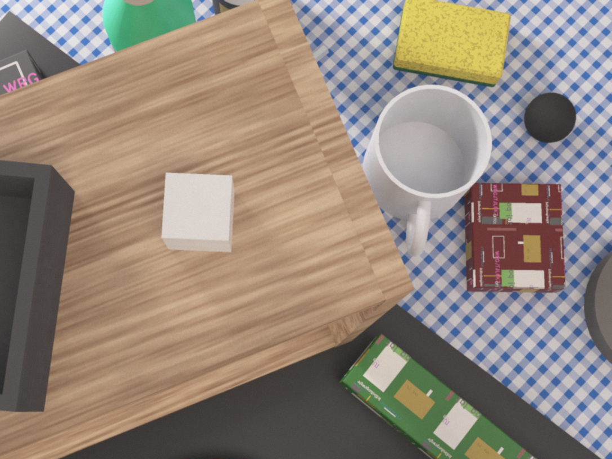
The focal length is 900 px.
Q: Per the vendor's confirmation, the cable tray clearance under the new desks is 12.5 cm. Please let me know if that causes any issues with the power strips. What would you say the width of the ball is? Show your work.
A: Distance from the camera ≈ 70.3 cm
Edge pixels: (531, 136), (568, 99)
Size in the image = √((568 - 531)² + (136 - 99)²) = 52 px
Physical size = distance from the camera × size in the image / focal length = 70.3 × 52 / 900 = 4.1 cm
